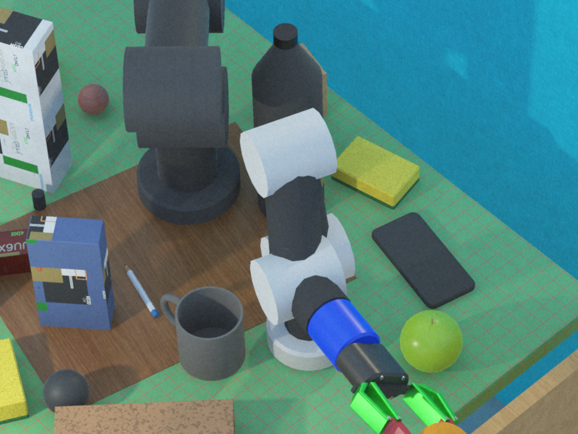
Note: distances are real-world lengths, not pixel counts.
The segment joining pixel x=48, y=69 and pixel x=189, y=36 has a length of 0.21 meters.
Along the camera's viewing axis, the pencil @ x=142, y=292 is 2.97 meters out.
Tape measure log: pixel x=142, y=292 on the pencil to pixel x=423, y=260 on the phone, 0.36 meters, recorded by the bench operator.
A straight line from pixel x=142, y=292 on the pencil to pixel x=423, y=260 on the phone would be 0.36 meters long.
